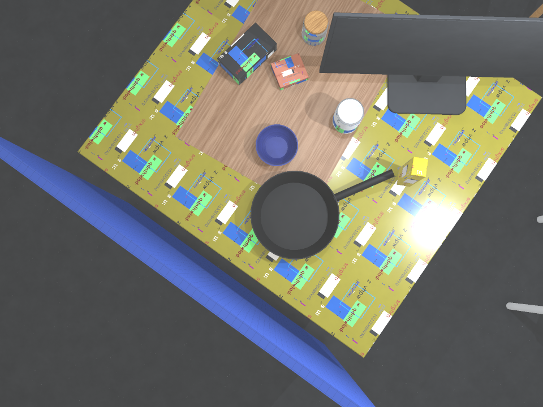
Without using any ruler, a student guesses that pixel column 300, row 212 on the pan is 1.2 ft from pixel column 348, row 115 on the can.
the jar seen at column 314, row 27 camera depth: 5.7 ft.
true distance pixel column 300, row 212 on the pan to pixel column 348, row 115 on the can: 1 ft.
